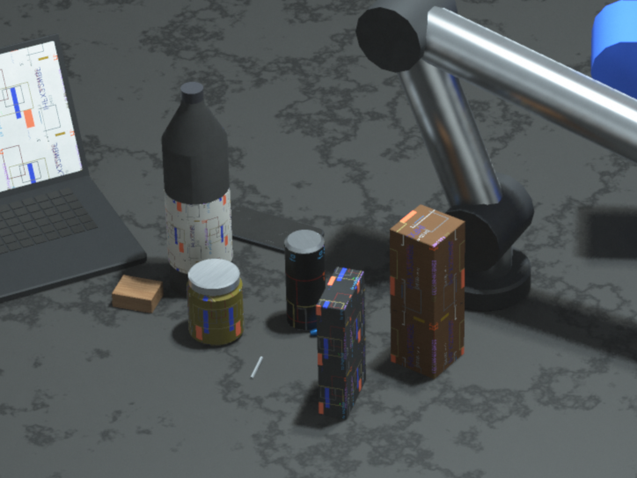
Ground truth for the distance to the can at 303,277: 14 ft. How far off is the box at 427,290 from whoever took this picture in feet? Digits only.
14

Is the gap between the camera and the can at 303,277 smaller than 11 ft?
No.

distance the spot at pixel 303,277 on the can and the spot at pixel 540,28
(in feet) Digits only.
3

